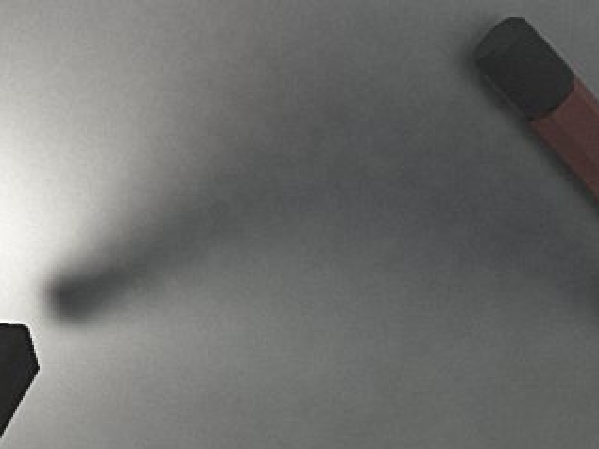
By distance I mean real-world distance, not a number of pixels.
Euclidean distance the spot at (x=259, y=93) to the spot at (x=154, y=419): 6.7 cm
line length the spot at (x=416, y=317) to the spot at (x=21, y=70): 7.7 cm
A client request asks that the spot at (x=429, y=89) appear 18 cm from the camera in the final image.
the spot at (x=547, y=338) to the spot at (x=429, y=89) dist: 5.2 cm
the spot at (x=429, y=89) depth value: 8.2 cm
